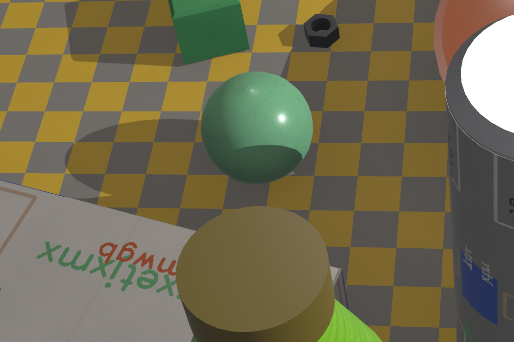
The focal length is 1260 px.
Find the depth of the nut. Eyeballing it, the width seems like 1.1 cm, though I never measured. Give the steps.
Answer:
Physical size ≈ 1.4 cm
Edge pixels: (305, 33), (338, 28)
Size in the image = √((338 − 305)² + (33 − 28)²) = 33 px
Depth = focal length × physical size / size in the image = 1260 × 1.4 / 33 = 53.5 cm
